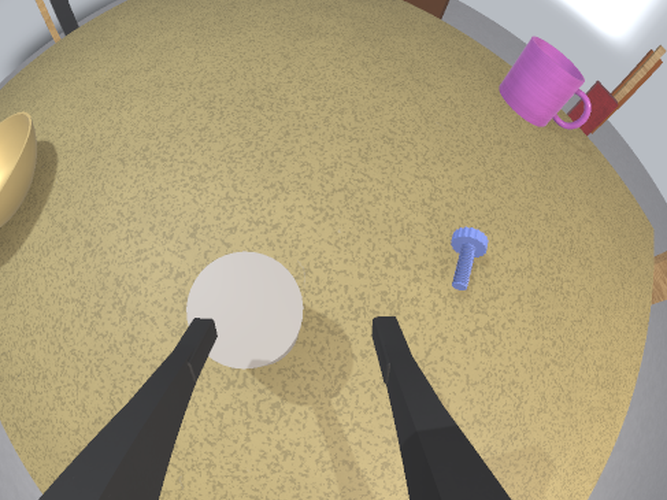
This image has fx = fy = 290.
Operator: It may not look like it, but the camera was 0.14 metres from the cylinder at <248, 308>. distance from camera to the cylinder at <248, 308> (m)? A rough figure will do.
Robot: 0.14 metres
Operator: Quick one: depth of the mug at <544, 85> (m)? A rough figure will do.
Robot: 0.29 metres
